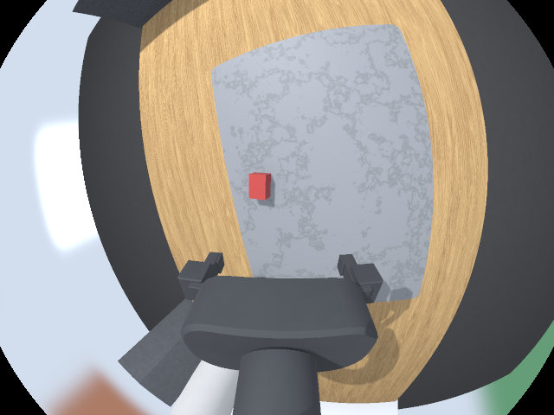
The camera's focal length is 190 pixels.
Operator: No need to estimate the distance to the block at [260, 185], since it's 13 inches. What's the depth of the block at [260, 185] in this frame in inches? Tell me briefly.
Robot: The range from the camera to the block at [260, 185] is 13 inches.
